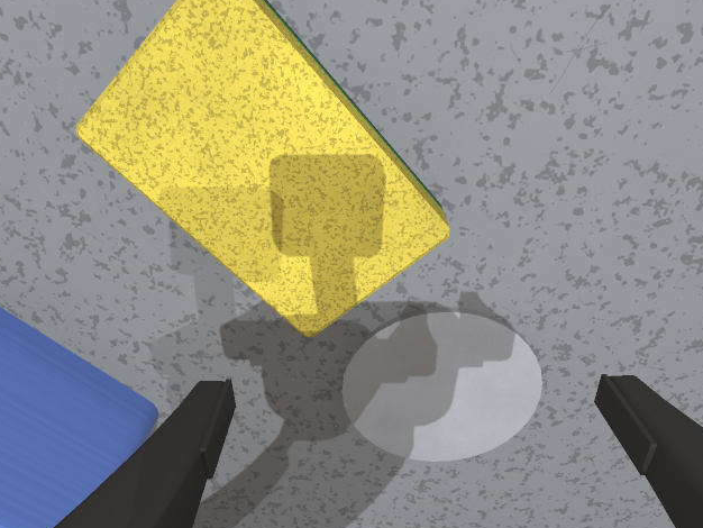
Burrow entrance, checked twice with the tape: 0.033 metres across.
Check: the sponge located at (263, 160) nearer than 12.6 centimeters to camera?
no

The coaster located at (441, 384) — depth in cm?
About 22.3 centimeters.

